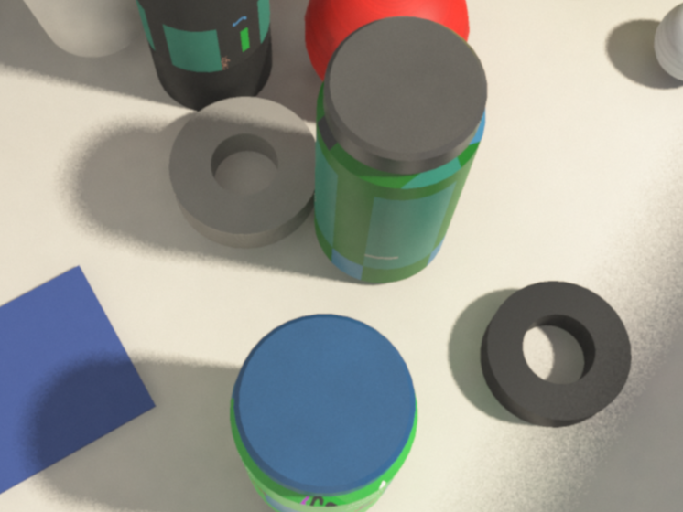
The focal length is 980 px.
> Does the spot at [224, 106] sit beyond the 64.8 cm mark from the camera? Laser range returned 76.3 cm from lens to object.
yes
